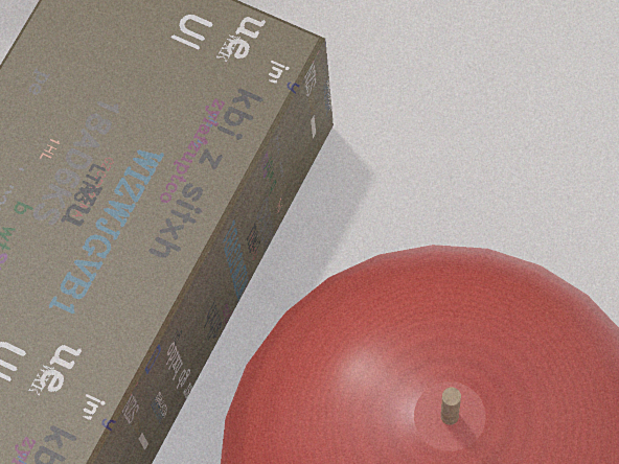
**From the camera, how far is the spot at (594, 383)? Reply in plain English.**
I'd say 25.9cm.

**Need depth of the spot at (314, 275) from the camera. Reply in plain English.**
It's about 32.7cm away.

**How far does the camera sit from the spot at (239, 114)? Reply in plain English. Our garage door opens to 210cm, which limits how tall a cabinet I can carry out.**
The camera is 29.9cm from the spot at (239, 114).

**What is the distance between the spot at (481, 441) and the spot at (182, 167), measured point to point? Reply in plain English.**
It's about 7.4cm.

